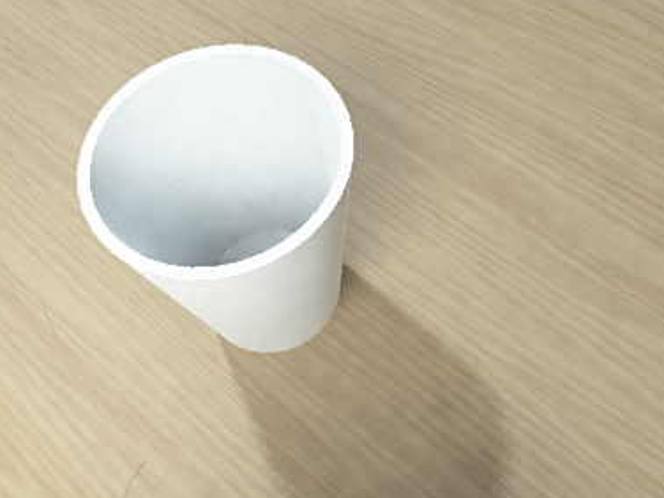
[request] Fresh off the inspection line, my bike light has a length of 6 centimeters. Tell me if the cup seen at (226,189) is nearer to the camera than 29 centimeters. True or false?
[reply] True
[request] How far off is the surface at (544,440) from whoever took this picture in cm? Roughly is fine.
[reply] 22 centimeters
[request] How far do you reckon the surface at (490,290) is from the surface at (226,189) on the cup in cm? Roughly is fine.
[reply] 10 centimeters
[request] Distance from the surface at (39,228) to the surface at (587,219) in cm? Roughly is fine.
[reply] 21 centimeters
